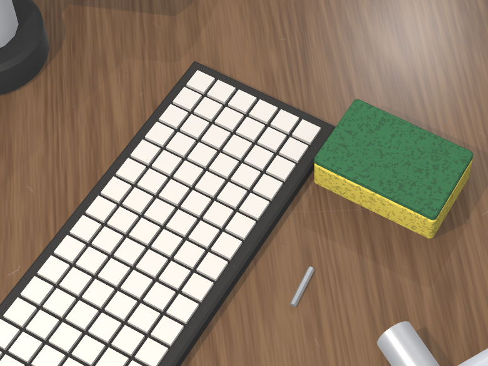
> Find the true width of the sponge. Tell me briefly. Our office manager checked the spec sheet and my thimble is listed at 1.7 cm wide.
Roughly 7.2 cm.
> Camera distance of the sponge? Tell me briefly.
Around 90.4 cm.
